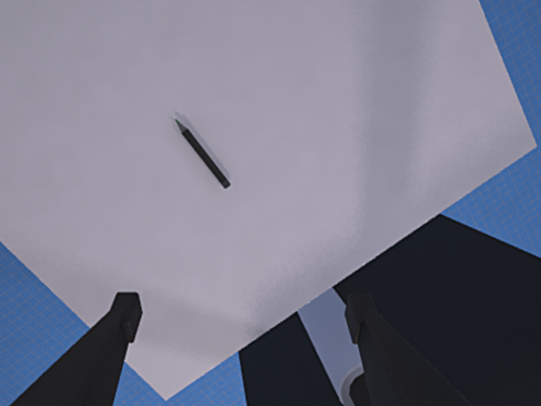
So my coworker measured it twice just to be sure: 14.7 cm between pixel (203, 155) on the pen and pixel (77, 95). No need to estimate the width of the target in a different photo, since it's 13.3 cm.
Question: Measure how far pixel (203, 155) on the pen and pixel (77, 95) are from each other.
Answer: 14.7 cm

